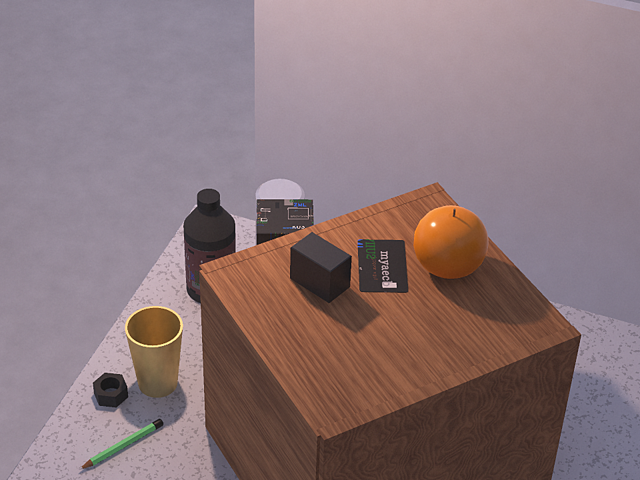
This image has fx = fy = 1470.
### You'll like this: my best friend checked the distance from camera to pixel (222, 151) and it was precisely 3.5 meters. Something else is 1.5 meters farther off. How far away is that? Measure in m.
5

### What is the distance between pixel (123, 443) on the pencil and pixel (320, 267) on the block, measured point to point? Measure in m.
0.4

